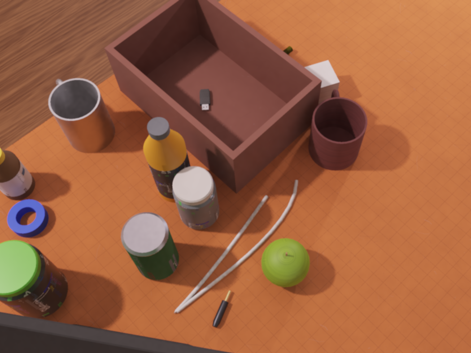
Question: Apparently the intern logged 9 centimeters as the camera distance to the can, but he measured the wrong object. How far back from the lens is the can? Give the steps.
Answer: True size ≈ 6.3 cm
Edges: (131, 258), (170, 233)
Size in pixels = √((170 - 131)² + (258 - 233)²) = 46 px
Focal length ≈ 570 px
Distance = focal length × true size / size in pixels = 570 × 6.3 / 46 = 78.1 cm
